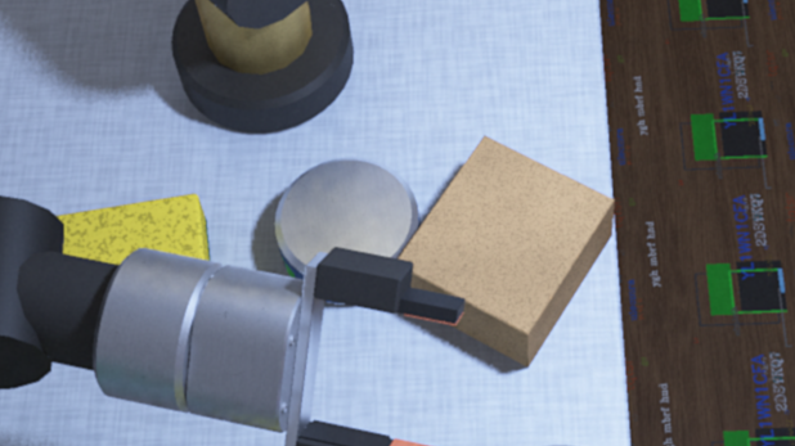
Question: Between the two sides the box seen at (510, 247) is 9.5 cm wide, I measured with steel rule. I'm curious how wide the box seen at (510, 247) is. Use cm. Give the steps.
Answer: Actual span = 9.5 cm, as given
So the width is 9.5 cm.
